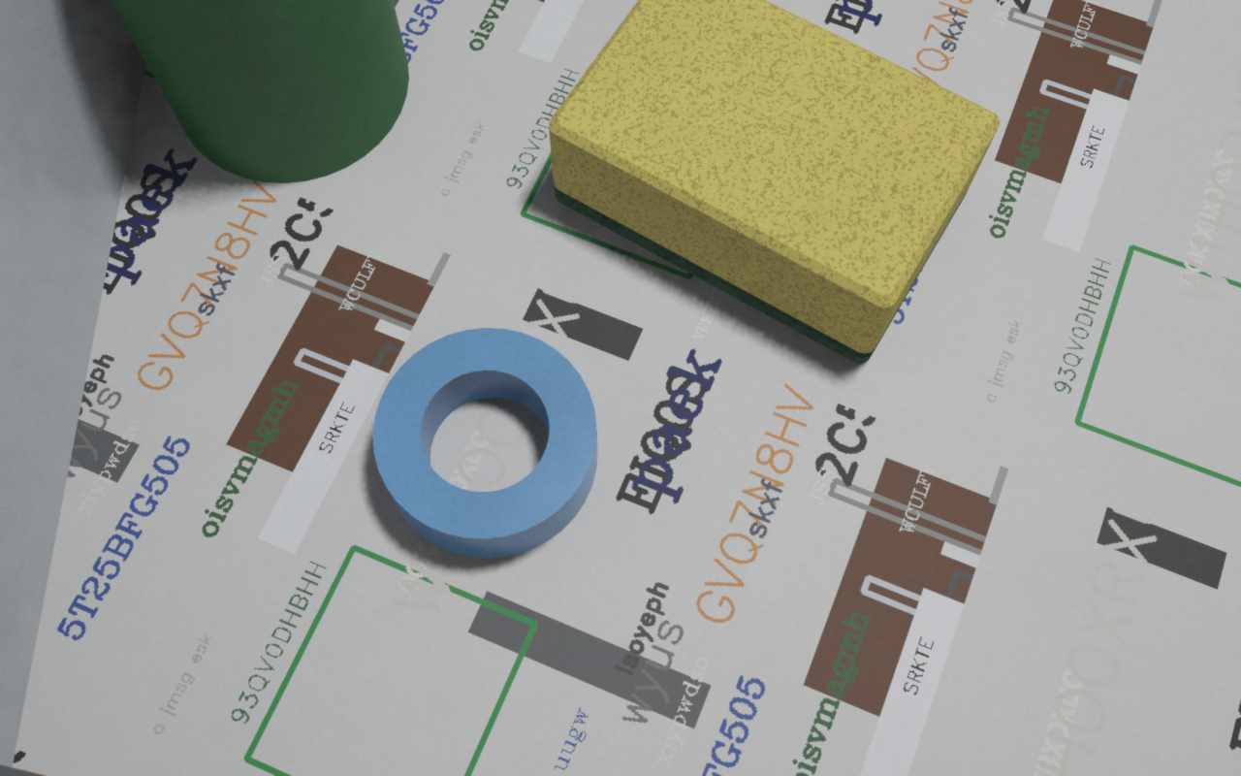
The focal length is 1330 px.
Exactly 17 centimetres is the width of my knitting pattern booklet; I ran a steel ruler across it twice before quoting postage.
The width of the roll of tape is 5.5 centimetres.
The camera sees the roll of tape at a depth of 33.9 centimetres.
